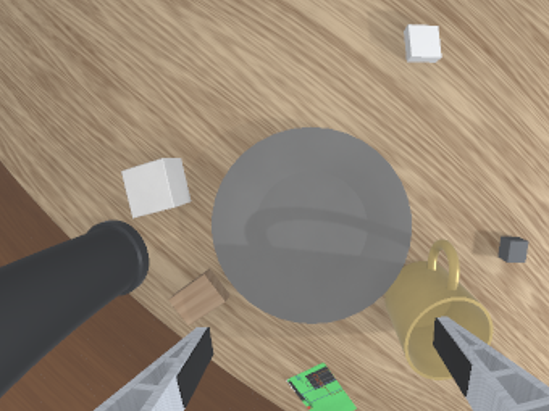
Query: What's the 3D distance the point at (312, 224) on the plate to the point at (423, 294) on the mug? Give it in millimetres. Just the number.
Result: 136
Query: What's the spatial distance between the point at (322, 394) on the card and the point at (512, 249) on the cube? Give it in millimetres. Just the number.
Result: 284
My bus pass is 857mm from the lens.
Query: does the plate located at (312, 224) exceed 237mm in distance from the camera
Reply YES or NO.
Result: YES.
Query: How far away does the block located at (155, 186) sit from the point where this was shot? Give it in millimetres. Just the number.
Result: 344
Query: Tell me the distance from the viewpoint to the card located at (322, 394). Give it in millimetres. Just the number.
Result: 404
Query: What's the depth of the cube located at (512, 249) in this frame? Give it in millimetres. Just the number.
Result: 329
